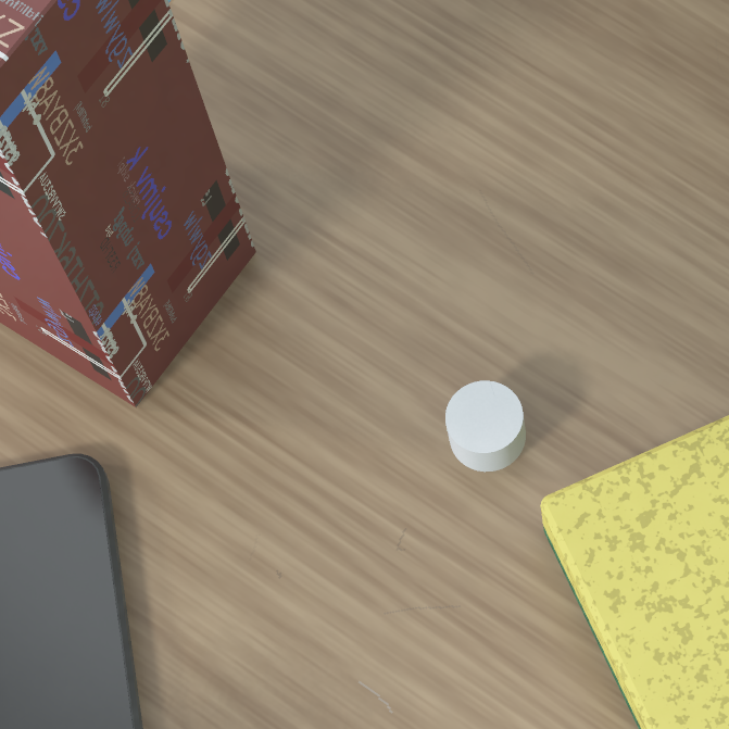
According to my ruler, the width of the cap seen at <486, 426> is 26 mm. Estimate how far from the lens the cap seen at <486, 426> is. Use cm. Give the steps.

Actual span ≈ 2.6 cm (from the question)
Opposite edges: (447, 433), (523, 418)
Span in pixels = √((523 − 447)² + (433 − 418)²) = 77 px
Focal length ≈ 2540 px
Distance from the camera = focal length × actual span / span in pixels = 2540 × 2.6 / 77 = 85.8 cm
